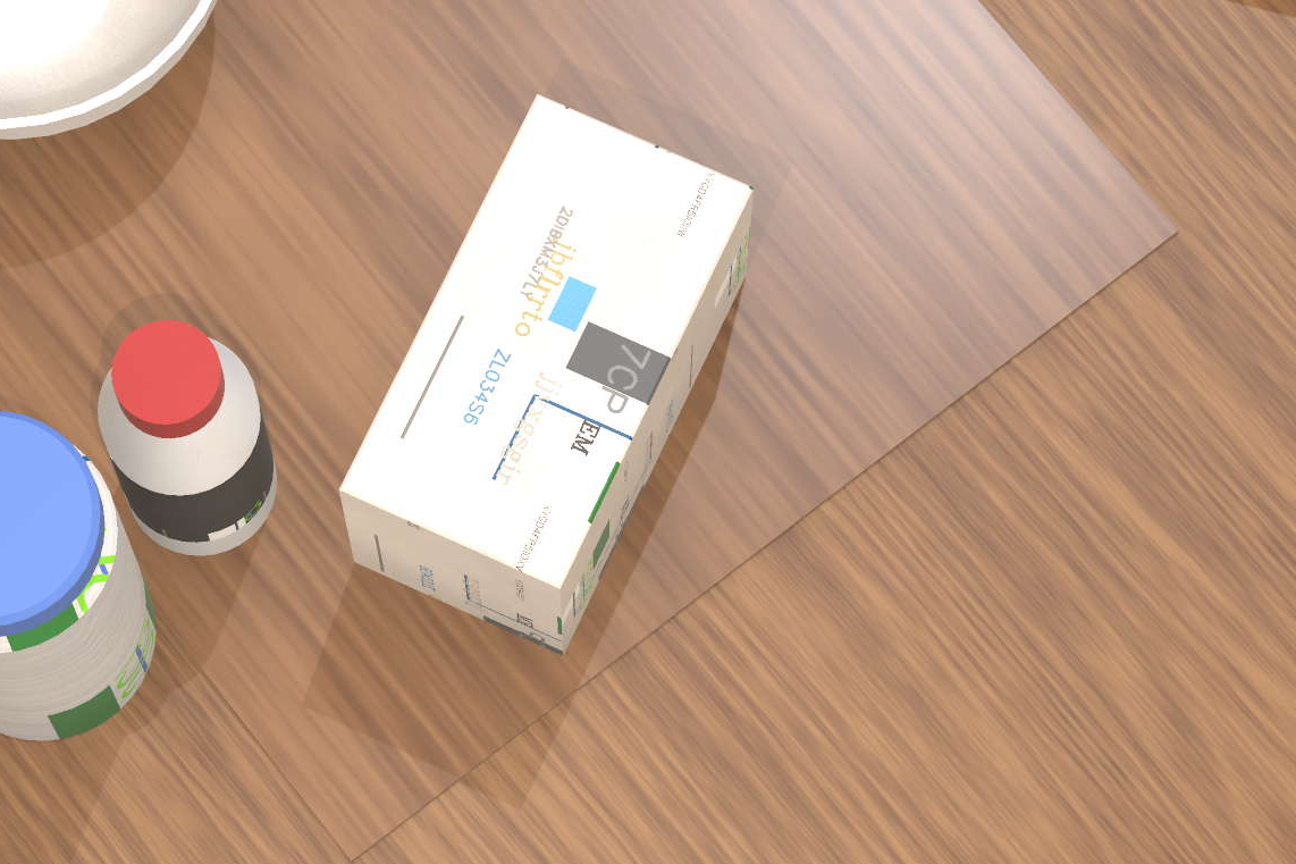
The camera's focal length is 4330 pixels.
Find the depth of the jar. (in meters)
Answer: 1.145m
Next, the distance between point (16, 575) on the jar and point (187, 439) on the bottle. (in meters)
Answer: 0.075m
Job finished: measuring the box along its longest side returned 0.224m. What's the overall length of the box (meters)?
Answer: 0.224m
